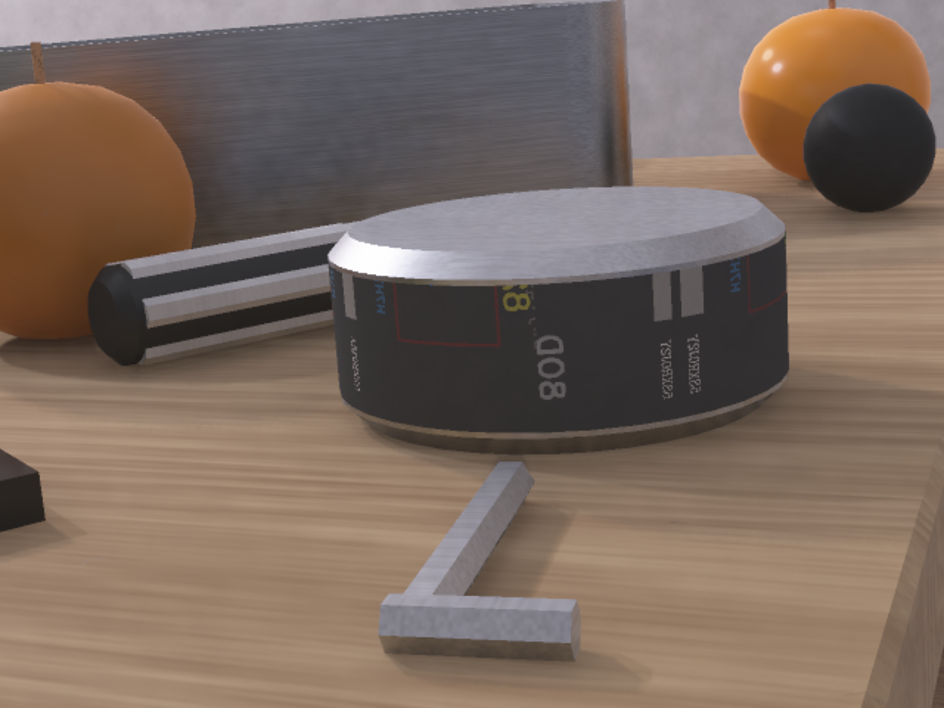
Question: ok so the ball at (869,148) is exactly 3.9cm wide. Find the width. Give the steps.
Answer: Physical span = 3.9 cm (as stated)
So the width is 3.9 cm.
